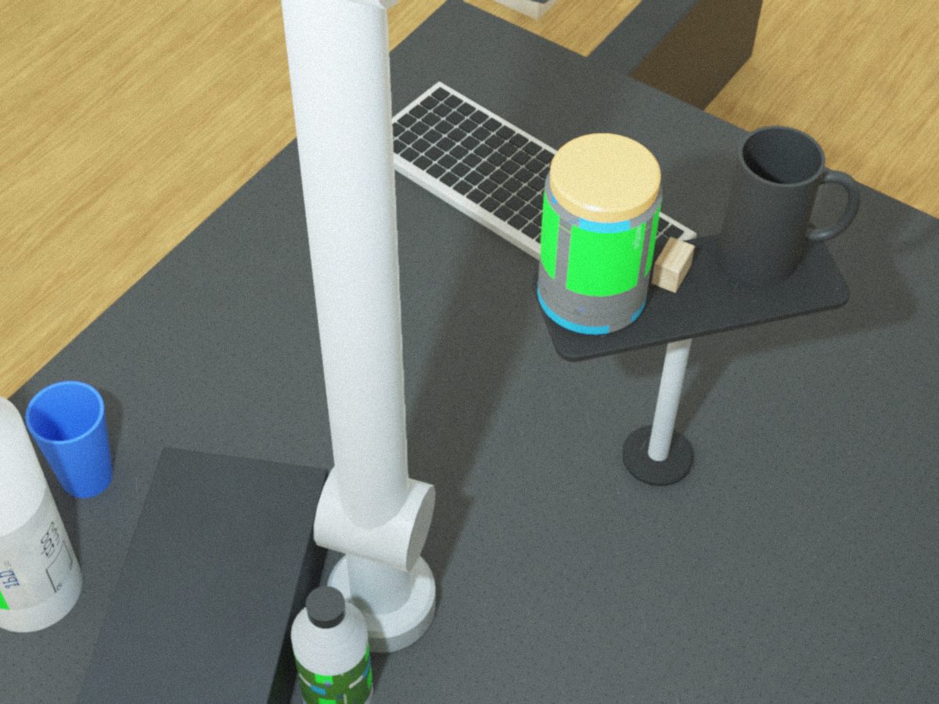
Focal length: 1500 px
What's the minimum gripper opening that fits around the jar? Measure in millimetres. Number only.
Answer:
84
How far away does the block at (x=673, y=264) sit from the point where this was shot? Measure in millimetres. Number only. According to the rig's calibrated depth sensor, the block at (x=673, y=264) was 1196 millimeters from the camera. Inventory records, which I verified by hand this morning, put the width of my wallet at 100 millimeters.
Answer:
1196
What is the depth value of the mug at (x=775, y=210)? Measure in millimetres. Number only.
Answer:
1149
